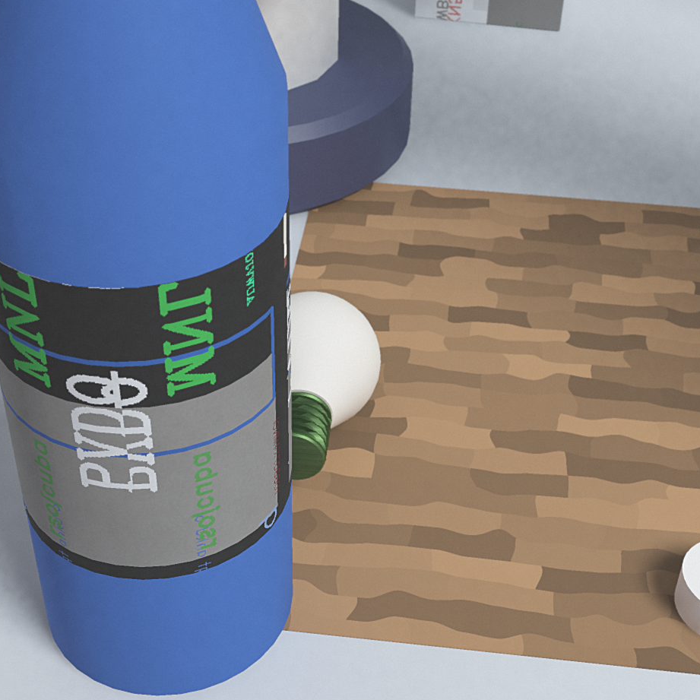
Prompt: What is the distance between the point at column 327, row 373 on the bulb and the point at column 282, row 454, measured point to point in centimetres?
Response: about 6.6 cm

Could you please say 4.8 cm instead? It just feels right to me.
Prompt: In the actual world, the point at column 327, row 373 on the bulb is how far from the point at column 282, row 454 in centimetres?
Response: about 6.6 cm

